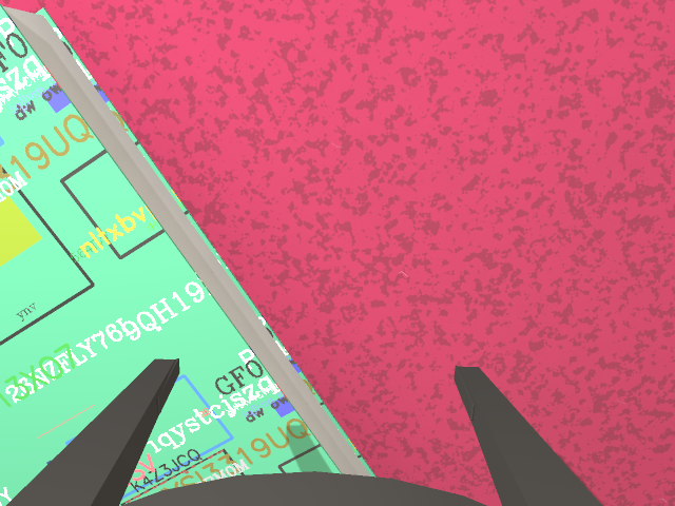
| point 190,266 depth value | 180 mm |
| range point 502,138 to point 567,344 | 86 mm |
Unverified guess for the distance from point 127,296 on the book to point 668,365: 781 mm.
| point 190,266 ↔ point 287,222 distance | 41 mm |
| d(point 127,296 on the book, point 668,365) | 207 mm |
